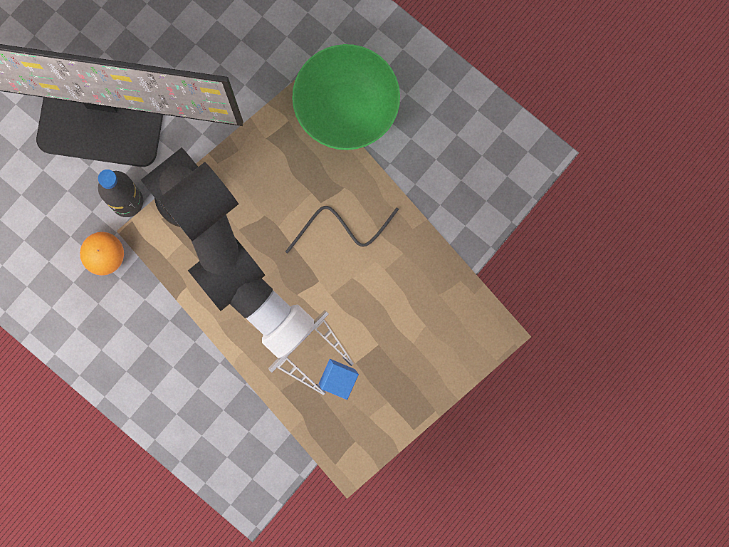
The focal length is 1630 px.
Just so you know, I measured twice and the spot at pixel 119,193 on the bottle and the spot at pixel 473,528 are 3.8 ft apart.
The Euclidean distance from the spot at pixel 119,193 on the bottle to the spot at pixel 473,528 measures 3.8 ft.
